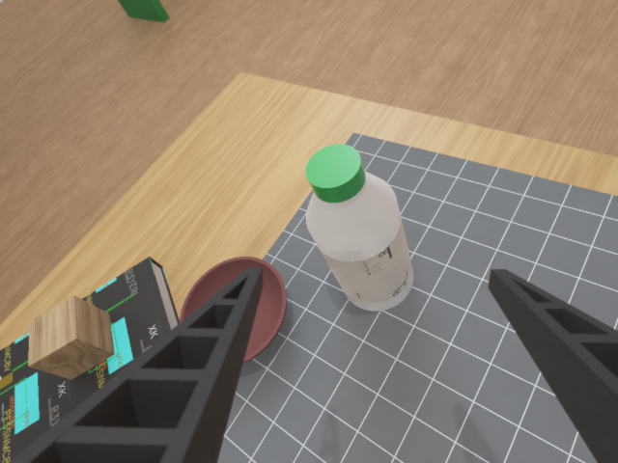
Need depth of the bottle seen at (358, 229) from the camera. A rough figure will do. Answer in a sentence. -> It's roughly 22 cm from the lens.
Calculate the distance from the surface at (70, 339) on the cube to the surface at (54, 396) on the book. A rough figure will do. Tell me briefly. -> roughly 7 cm
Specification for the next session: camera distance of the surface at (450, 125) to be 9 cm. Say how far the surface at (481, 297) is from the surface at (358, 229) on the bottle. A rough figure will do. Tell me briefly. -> Close to 12 cm.
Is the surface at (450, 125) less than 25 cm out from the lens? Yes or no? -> No
